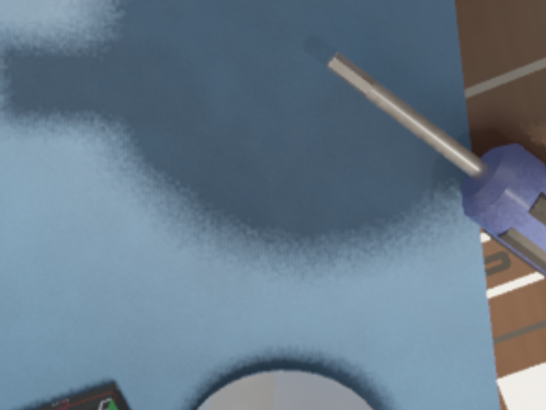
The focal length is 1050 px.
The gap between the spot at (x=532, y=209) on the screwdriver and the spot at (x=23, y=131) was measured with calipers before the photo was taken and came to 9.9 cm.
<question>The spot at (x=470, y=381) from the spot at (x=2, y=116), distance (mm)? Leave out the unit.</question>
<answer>113</answer>
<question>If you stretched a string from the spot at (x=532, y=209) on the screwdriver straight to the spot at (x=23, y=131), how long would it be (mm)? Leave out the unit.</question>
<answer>99</answer>
